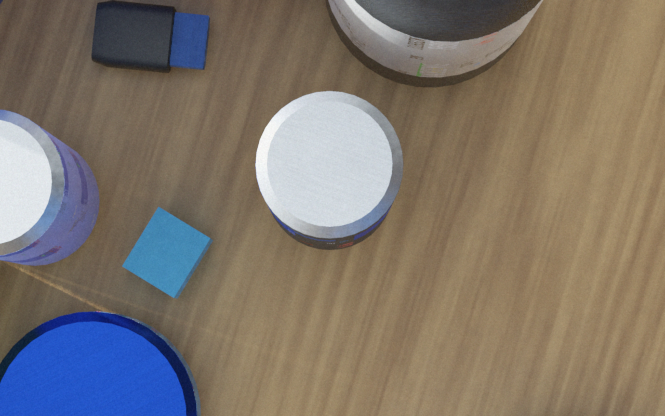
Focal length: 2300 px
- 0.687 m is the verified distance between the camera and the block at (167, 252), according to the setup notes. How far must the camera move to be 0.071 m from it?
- 0.616 m
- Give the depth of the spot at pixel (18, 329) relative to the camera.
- 0.702 m
